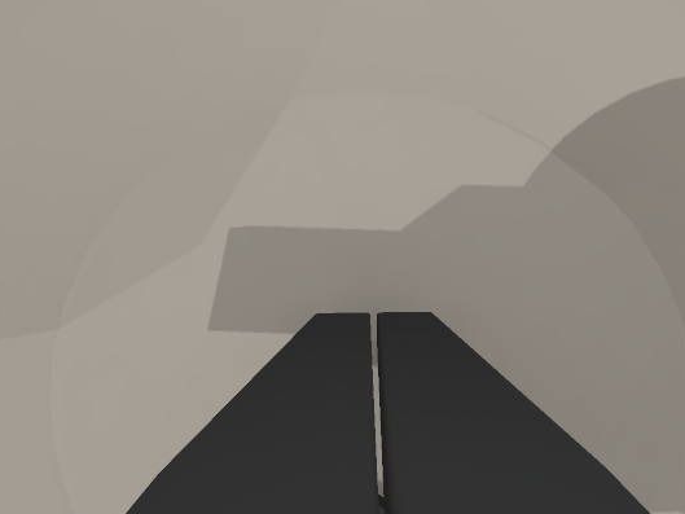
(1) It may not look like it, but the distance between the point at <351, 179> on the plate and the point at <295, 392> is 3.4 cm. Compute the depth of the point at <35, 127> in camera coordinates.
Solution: It's 8.6 cm away.
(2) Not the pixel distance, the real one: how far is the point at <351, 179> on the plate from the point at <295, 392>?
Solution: 3.4 cm
